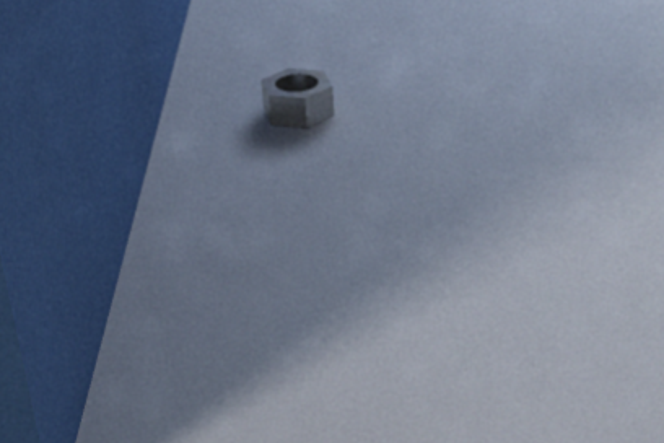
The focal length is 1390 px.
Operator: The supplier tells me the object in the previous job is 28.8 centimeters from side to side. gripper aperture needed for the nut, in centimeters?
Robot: The nut has a width of 1.4cm.
